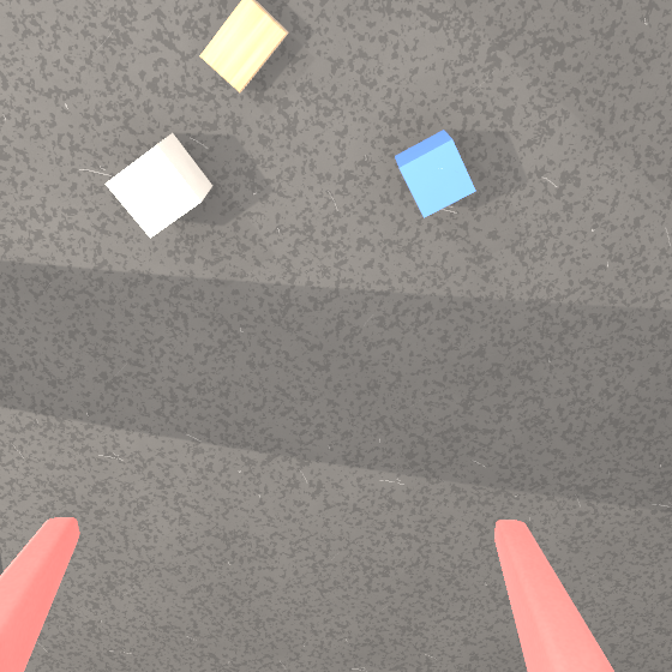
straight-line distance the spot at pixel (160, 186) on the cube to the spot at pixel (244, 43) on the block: 3.4 inches.
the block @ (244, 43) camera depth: 13.7 inches.
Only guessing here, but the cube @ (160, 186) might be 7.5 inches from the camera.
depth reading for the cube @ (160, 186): 14.2 inches.
